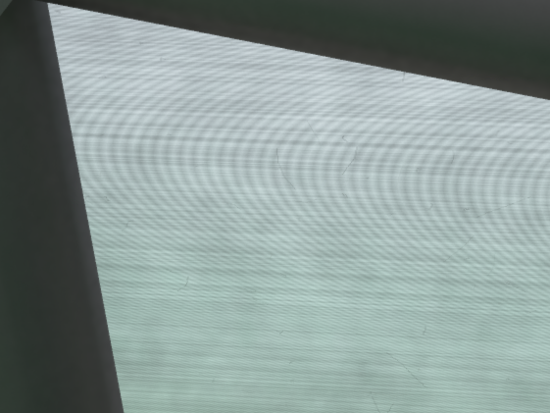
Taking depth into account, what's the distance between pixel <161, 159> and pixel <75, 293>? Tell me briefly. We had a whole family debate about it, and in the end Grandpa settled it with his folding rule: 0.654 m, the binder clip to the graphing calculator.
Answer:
My estimate is 0.593 m.
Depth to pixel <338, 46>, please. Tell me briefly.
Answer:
Approximately 0.617 m.
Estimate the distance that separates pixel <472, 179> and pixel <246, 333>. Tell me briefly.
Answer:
Around 0.227 m, point to point.
